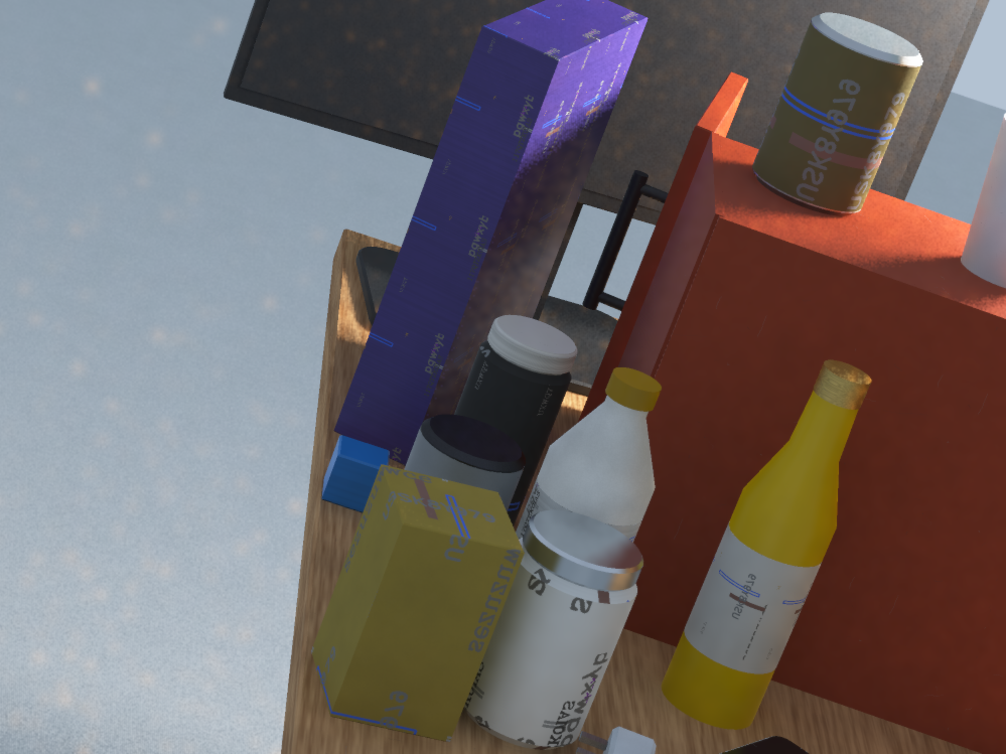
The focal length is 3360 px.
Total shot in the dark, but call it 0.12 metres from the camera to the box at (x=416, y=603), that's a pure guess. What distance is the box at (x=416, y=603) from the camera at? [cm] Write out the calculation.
Physical span ≈ 14.5 cm
Edge pixels: (371, 725), (462, 483)
Span in the image = √((462 - 371)² + (725 - 483)²) = 259 px
Depth = focal length × physical span / span in the image = 3360 × 14.5 / 259 = 188.1 cm
